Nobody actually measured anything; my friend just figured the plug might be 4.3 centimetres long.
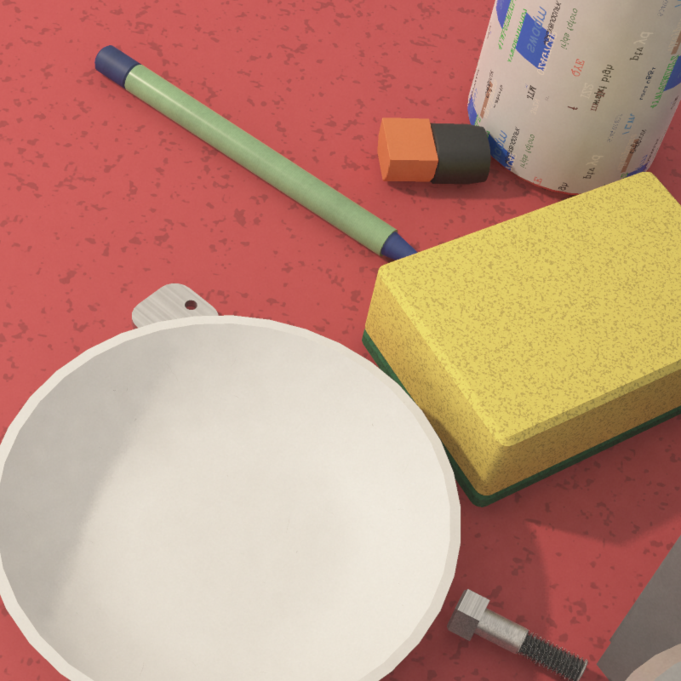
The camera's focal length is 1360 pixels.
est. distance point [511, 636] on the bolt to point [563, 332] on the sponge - 9.2 centimetres
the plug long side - 4 centimetres
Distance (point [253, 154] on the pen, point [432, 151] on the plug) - 6.2 centimetres
